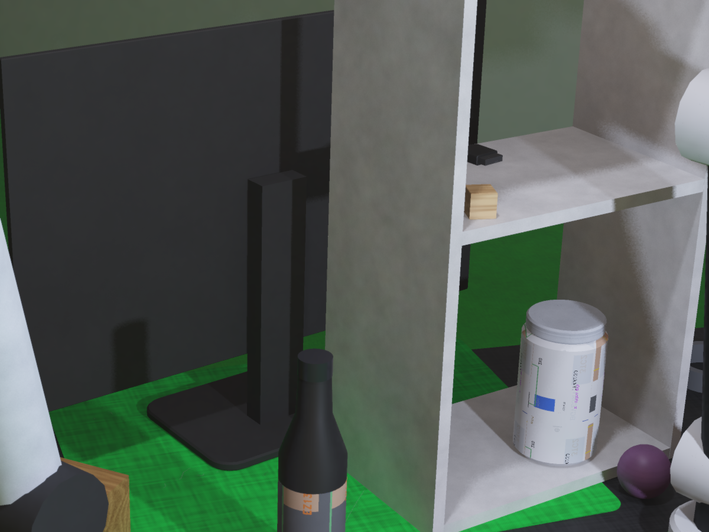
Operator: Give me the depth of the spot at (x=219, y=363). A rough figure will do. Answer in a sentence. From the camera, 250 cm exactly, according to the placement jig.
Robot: The range from the camera to the spot at (x=219, y=363) is 250 cm.
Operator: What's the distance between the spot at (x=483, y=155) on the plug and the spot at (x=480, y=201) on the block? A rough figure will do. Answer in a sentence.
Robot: The segment joining the spot at (x=483, y=155) on the plug and the spot at (x=480, y=201) on the block has a length of 11 cm.
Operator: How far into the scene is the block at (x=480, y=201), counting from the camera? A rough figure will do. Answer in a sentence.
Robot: The z-distance from the camera to the block at (x=480, y=201) is 97 cm.
